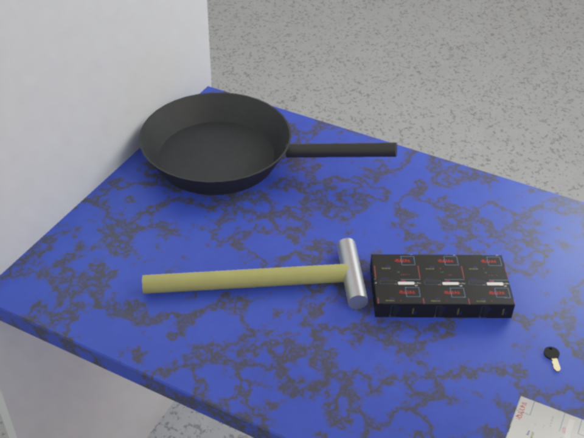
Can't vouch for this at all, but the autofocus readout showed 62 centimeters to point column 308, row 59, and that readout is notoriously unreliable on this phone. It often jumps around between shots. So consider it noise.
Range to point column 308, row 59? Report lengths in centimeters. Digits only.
292.3
